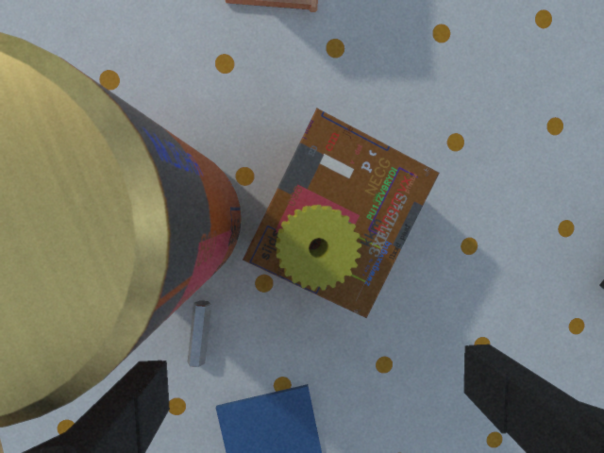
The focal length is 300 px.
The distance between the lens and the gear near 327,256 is 0.104 meters.
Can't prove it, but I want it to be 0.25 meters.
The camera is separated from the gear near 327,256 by 0.104 meters.
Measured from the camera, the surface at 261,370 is 0.168 meters away.
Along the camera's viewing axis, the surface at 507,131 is 0.169 meters out.
